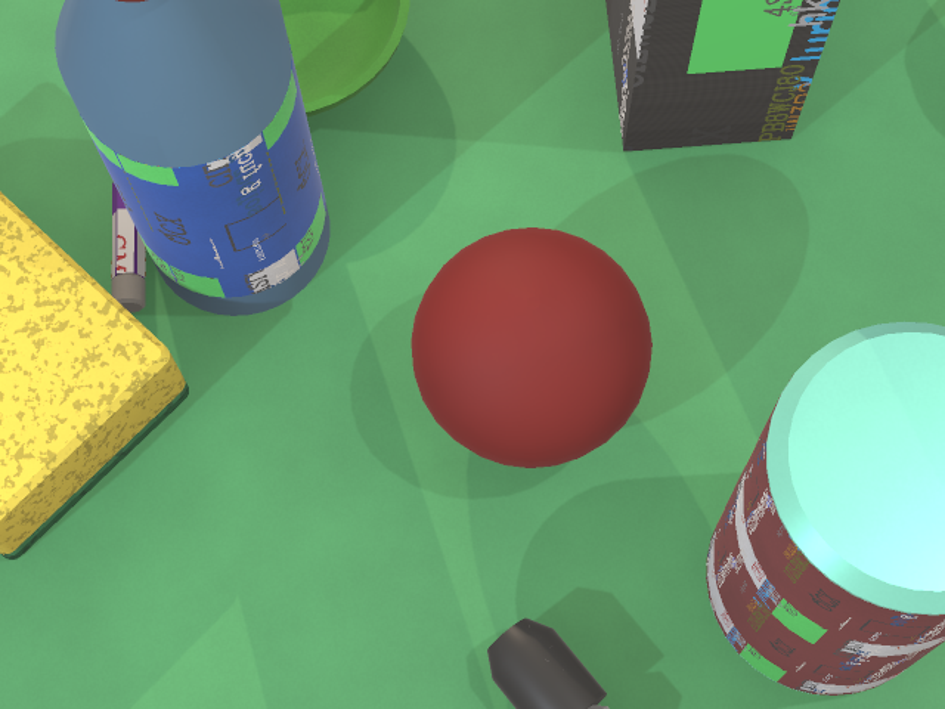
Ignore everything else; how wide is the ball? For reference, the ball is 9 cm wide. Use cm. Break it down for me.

True span = 9.0 cm (from the question)
So the width is 9.0 cm.
